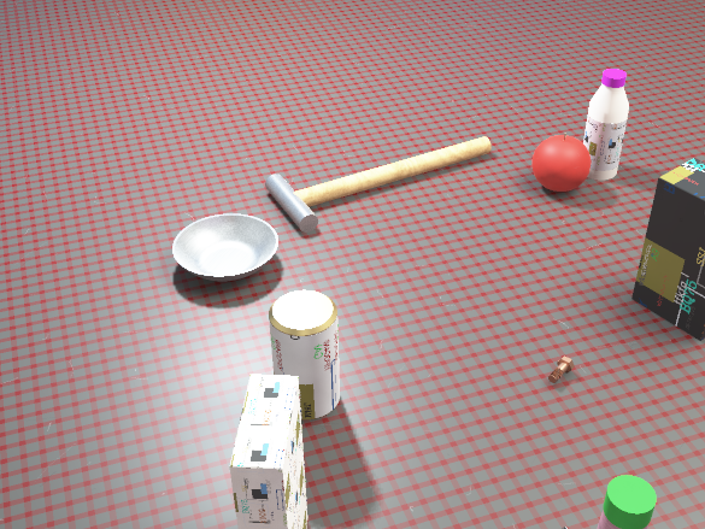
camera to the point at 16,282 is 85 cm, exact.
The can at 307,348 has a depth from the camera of 66.4 cm.
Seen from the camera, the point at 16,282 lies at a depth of 85 cm.
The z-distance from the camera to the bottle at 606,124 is 93.4 cm.
